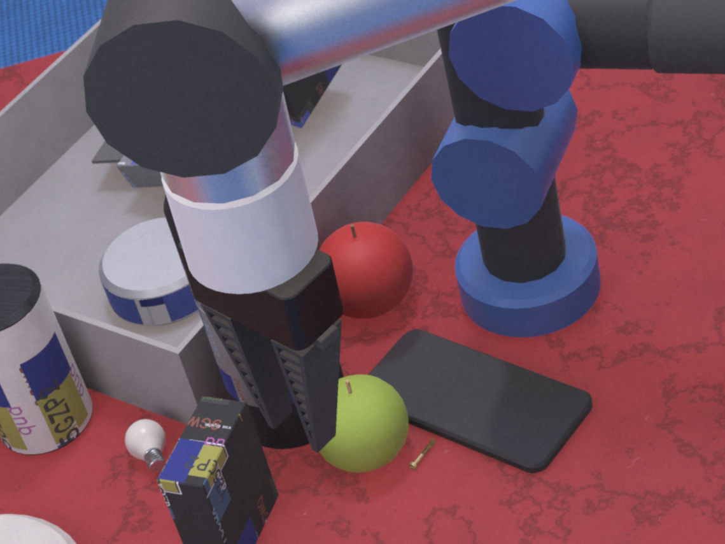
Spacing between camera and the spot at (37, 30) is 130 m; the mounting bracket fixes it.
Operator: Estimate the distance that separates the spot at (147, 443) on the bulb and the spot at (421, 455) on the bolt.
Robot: Roughly 7.1in.
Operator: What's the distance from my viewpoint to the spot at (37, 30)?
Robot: About 130.1in, going by the photo. Is 130 m a typo?
